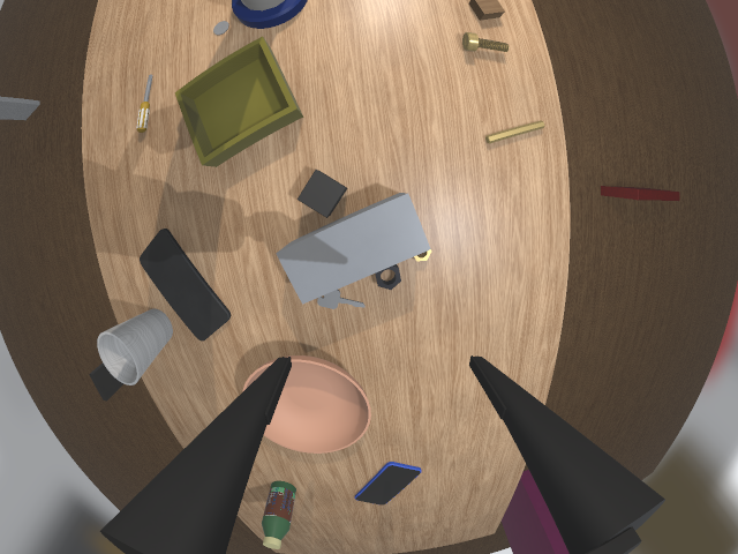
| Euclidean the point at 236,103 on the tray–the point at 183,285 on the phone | 8.8 inches |
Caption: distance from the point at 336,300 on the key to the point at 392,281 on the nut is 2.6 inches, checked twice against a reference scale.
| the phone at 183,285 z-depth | 11.9 inches |
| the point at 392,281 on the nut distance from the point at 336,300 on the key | 2.6 inches |
